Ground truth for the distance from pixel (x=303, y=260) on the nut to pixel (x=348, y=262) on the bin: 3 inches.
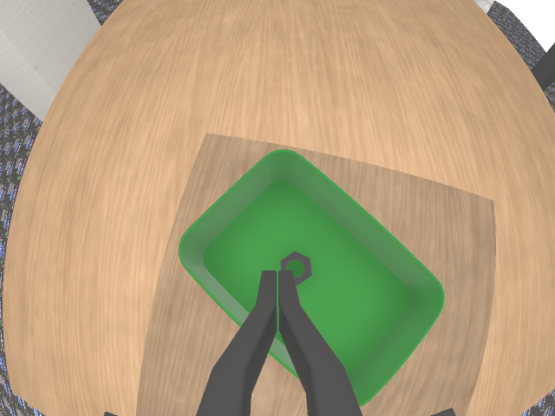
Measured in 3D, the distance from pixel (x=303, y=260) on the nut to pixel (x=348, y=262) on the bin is 3 inches.
